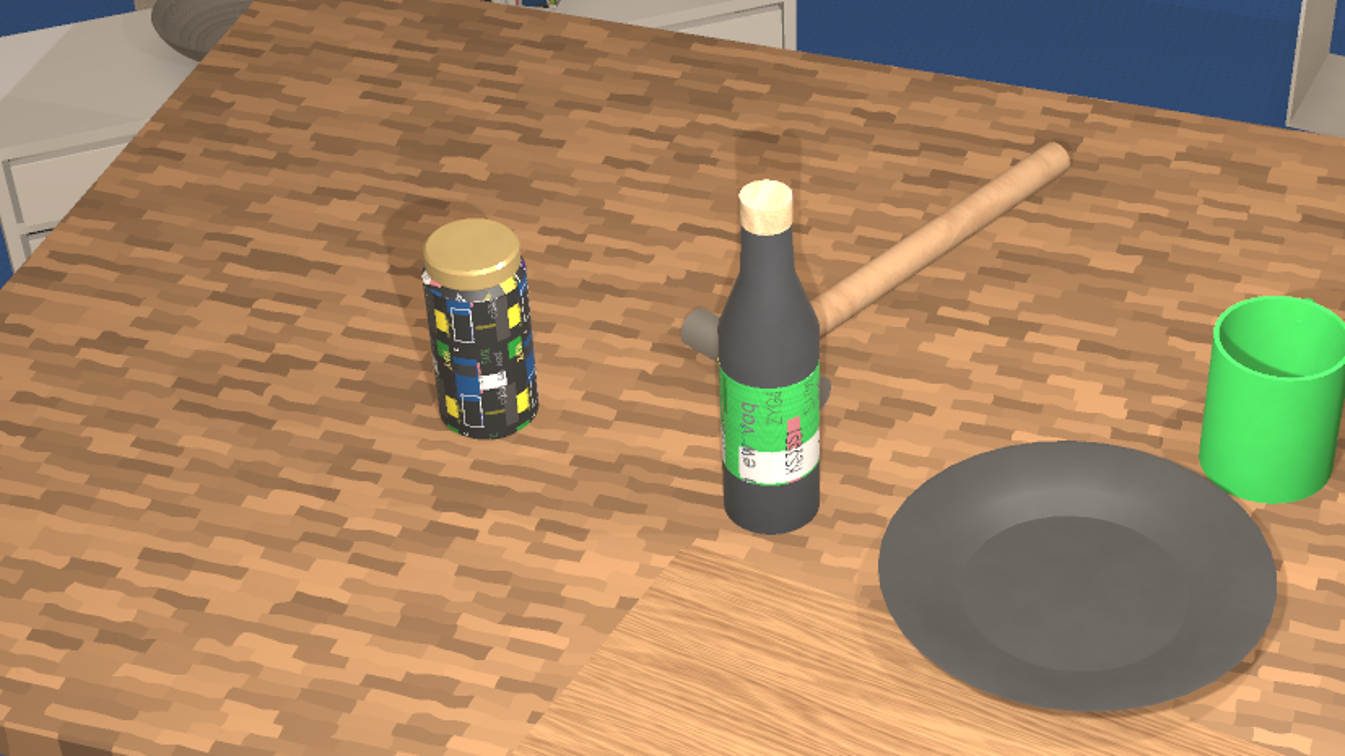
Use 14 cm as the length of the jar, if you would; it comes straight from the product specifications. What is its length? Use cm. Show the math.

True size = 14.0 cm, as given
No estimate is needed, so the answer is 14.0 cm.
